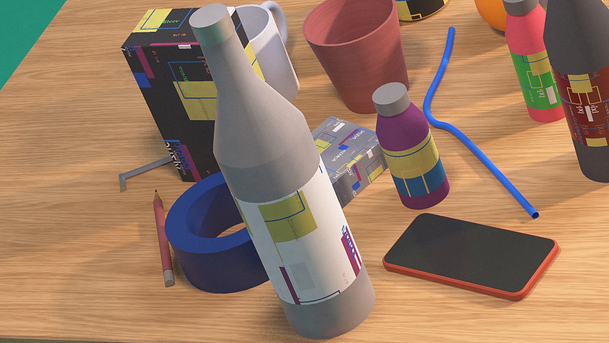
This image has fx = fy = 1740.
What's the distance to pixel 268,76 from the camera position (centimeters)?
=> 168 centimeters.
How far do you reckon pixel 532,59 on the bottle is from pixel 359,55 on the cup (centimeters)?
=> 17 centimeters.
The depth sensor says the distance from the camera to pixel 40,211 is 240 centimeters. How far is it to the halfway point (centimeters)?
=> 120 centimeters.
